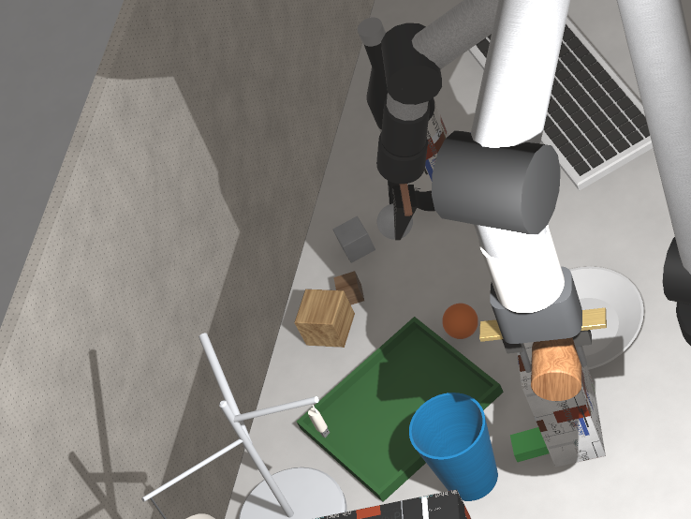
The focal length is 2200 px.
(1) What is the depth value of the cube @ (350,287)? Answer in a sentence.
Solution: The camera sees the cube @ (350,287) at a depth of 2.69 m.
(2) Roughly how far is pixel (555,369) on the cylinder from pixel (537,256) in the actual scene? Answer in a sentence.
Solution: Measured in 3D, the distance from pixel (555,369) on the cylinder to pixel (537,256) is 0.17 m.
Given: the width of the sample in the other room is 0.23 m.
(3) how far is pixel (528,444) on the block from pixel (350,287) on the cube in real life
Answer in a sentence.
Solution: Measured in 3D, the distance from pixel (350,287) on the cube to pixel (528,444) on the block is 0.33 m.
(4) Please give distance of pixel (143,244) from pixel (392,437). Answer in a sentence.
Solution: From pixel (143,244) to pixel (392,437) it is 0.58 m.
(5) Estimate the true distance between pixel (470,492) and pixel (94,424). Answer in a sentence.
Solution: Going straight from pixel (470,492) to pixel (94,424) covers 0.61 m.
